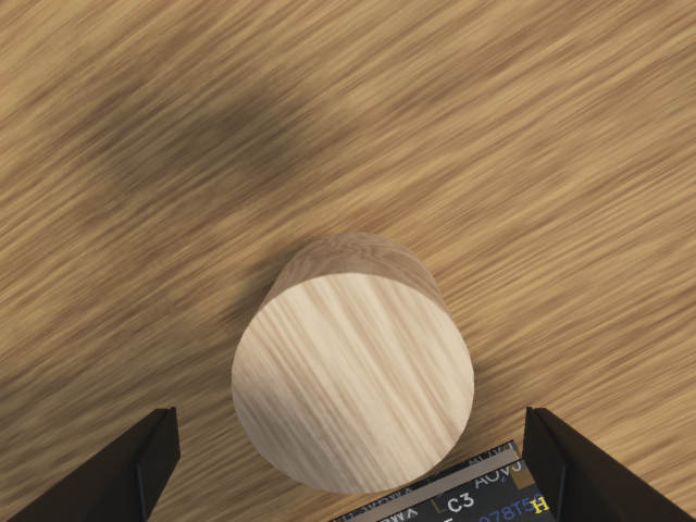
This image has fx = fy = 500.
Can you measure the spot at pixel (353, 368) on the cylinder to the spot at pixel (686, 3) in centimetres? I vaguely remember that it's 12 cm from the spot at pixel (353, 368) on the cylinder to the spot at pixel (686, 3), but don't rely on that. Approx. 13.5 cm
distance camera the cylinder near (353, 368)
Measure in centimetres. Approx. 11.5 cm
